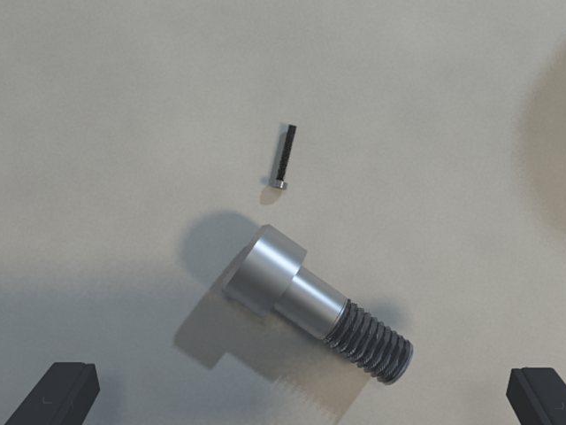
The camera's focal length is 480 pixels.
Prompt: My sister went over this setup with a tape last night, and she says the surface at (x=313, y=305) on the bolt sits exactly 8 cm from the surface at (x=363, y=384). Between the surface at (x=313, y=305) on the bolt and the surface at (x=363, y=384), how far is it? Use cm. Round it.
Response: 8 cm

